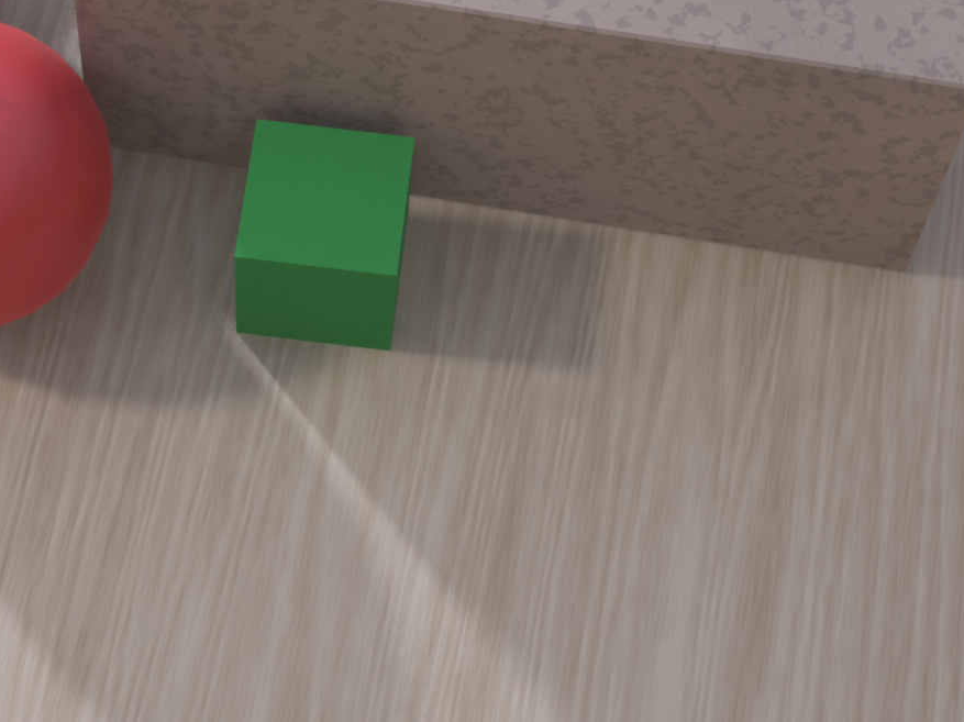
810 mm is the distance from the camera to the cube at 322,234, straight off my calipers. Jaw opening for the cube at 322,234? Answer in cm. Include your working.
Depth = 81.0 cm (as stated)
Edge pixels: (240, 224), (404, 244)
Span in the image = √((404 - 240)² + (244 - 224)²) = 165 px
Focal length ≈ 2740 px
True span = depth × span in the image / focal length = 81.0 × 165 / 2740 = 4.9 cm
